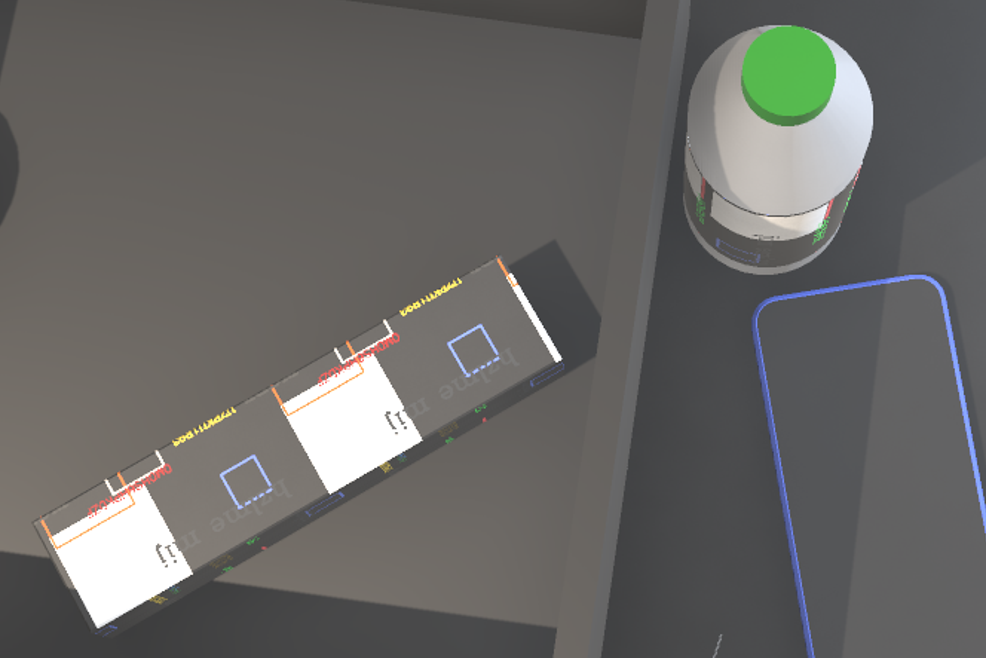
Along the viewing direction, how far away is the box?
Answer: 917 mm
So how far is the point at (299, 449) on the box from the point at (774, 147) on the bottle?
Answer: 217 mm
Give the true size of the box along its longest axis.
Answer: 194 mm
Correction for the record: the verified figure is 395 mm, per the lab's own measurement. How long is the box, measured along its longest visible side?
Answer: 395 mm
